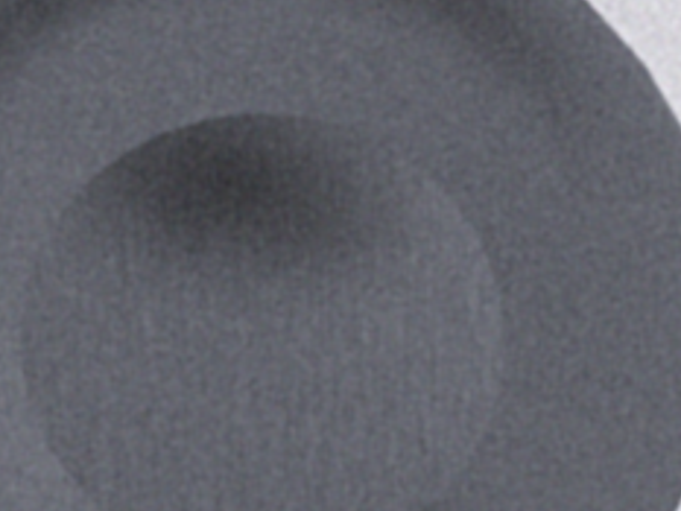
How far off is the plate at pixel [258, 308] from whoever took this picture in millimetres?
210
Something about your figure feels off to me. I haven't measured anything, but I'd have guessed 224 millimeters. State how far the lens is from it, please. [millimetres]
210
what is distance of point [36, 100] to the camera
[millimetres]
187
